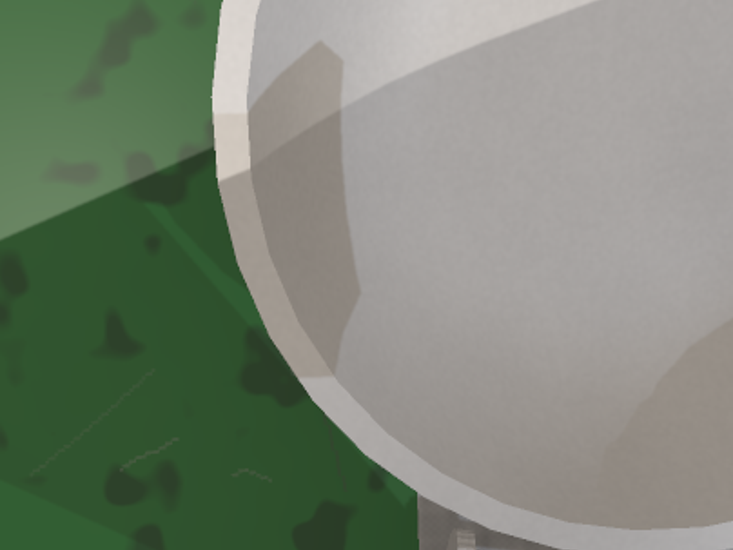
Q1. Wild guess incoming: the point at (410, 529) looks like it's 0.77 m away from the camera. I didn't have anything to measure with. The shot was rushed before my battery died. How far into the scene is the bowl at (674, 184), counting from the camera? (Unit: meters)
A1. around 0.11 m

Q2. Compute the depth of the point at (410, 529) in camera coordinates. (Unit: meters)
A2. around 0.12 m

